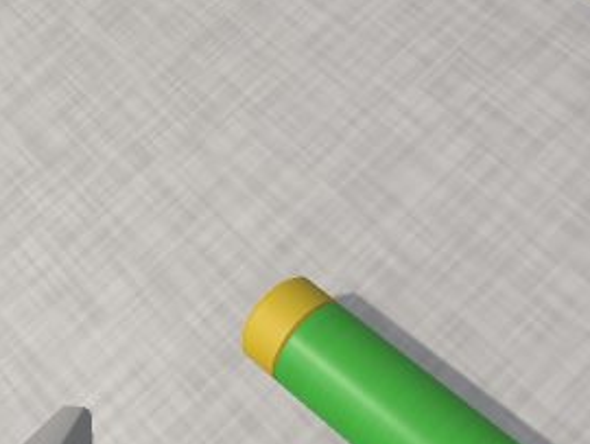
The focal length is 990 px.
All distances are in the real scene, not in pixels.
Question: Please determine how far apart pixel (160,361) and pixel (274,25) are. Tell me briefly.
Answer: As the crow flies, pixel (160,361) to pixel (274,25) is 8.2 cm.

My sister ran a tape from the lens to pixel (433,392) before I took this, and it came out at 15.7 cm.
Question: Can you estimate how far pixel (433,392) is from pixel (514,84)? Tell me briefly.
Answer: Going straight from pixel (514,84) to pixel (433,392) covers 7 cm.

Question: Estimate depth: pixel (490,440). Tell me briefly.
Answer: The distance between the lens and pixel (490,440) is 15.1 cm.

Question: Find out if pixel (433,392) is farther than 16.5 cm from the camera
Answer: no

